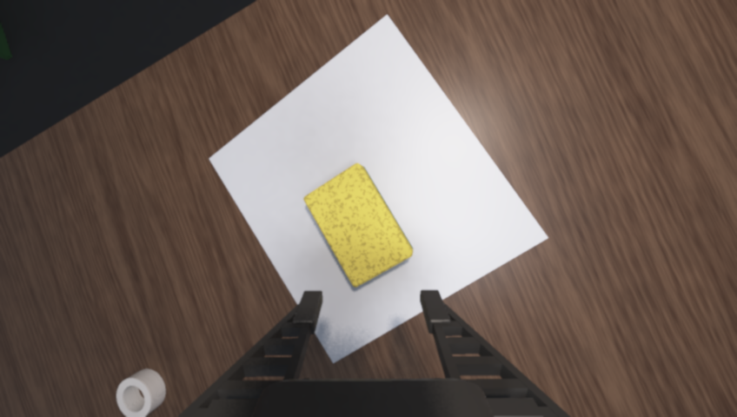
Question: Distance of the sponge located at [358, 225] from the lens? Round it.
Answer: 26 cm

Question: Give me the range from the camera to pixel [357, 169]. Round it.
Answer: 26 cm

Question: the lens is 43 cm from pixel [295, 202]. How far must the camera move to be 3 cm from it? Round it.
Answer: 40 cm

